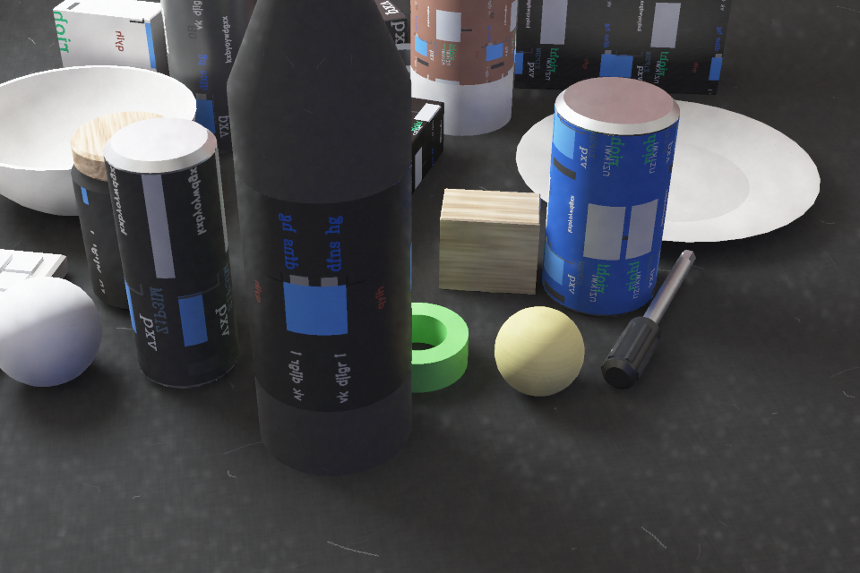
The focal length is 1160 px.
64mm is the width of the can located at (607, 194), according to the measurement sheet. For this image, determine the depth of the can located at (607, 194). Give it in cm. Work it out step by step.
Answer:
Physical span = 6.4 cm, as given
Edge pixels: (548, 192), (667, 202)
Span in the image = √((667 − 548)² + (202 − 192)²) = 119 px
Distance = focal length × physical span / span in the image = 1160 × 6.4 / 119 = 62.4 cm
